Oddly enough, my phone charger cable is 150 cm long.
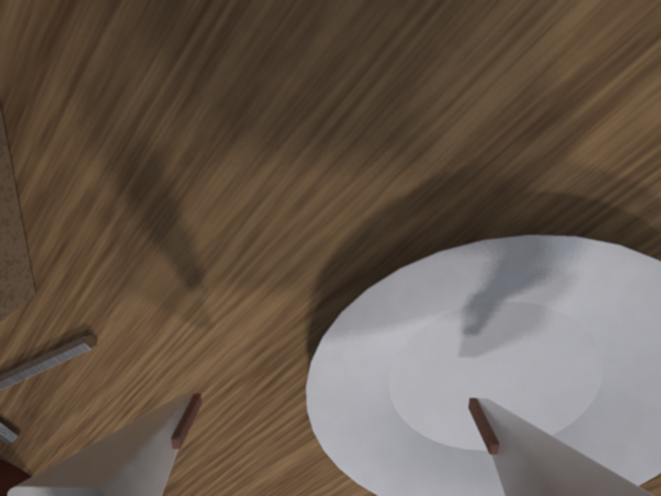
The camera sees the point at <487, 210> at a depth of 13 cm.
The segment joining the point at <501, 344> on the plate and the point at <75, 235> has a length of 16 cm.
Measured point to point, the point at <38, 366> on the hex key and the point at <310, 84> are 16 cm apart.
